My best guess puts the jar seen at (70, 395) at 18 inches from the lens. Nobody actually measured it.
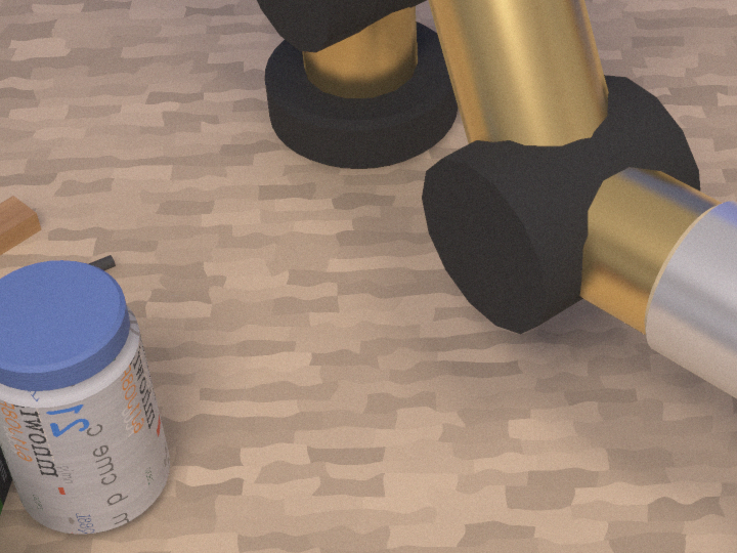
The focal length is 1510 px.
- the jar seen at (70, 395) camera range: 24.2 inches
